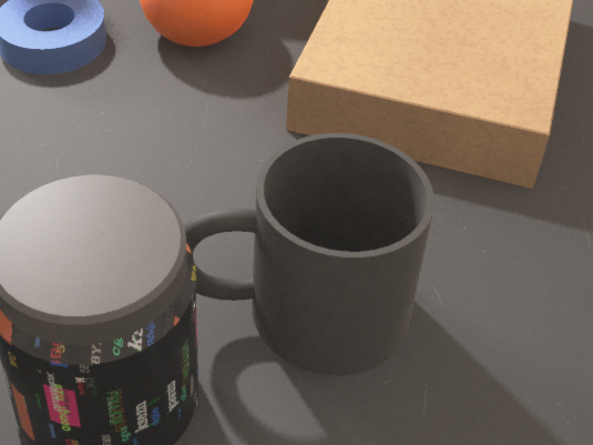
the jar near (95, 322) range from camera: 31 cm
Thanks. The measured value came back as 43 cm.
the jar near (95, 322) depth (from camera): 43 cm
